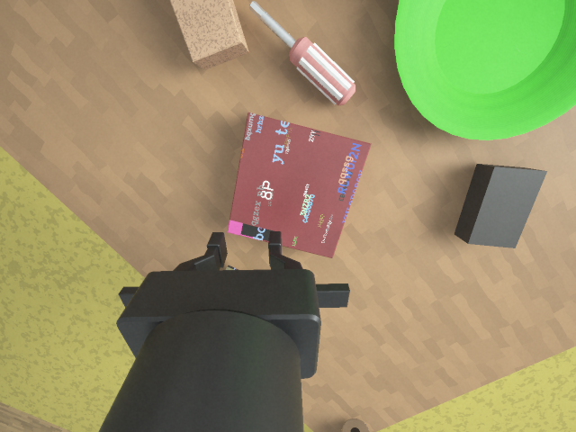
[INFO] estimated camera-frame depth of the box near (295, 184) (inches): 7.5
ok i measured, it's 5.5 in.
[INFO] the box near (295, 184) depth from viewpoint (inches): 5.5
